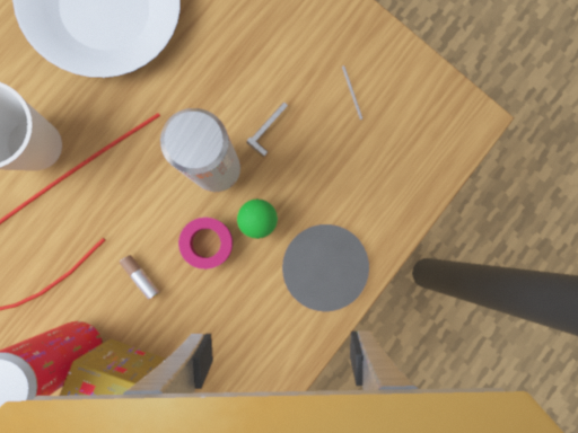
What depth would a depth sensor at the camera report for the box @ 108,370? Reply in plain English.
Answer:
The box @ 108,370 has a depth from the camera of 37.7cm.
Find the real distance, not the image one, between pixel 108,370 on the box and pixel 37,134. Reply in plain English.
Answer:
In the real scene, pixel 108,370 on the box and pixel 37,134 are separated by 22.5cm, point to point.
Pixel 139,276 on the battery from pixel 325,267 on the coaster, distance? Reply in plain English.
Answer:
Measured in 3D, the distance from pixel 139,276 on the battery to pixel 325,267 on the coaster is 19.9cm.
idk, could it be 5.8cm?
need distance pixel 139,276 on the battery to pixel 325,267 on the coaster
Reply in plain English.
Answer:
Measured point to point, pixel 139,276 on the battery and pixel 325,267 on the coaster are 19.9cm apart.
